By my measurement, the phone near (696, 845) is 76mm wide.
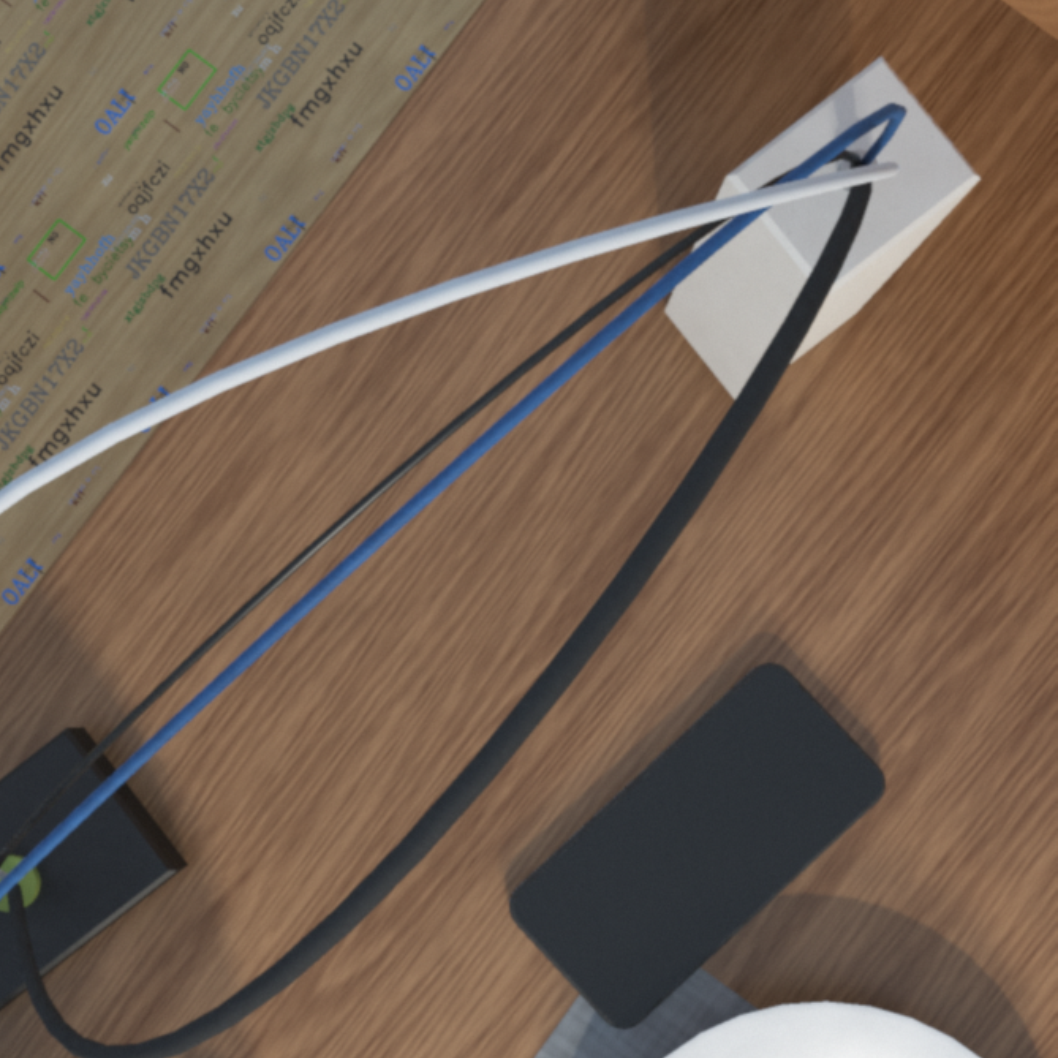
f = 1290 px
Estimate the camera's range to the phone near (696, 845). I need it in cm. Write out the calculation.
Physical size = 7.6 cm, as given
Endpoints: (635, 779), (758, 911)
Apparent size = √((758 - 635)² + (911 - 779)²) = 180 px
Distance = focal length · physical size / apparent size = 1290 · 7.6 / 180 = 54.5 cm
